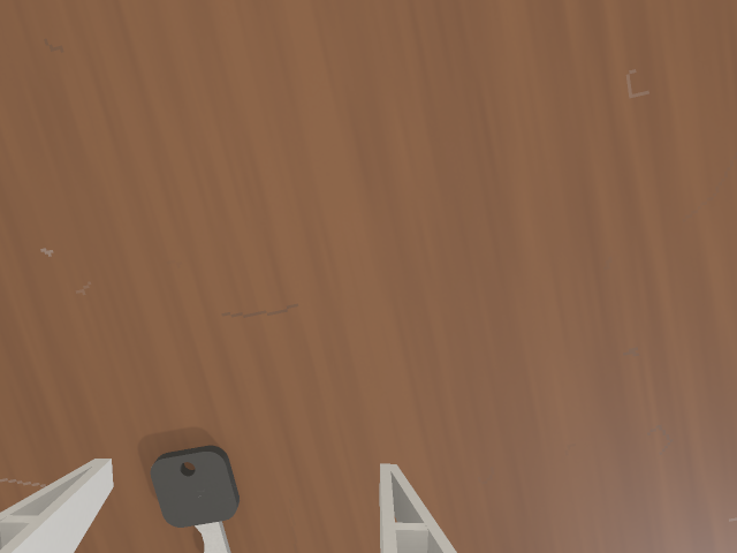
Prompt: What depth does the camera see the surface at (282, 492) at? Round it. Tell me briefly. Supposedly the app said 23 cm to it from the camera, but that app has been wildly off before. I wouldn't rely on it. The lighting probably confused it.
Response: I'd estimate 17 cm.

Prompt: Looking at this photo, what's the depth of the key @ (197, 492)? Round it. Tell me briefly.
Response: The key @ (197, 492) sits about 17 cm away.

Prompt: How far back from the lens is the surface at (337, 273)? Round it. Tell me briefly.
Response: 16 cm.

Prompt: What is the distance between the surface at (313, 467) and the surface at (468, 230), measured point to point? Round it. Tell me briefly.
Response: About 7 cm apart.

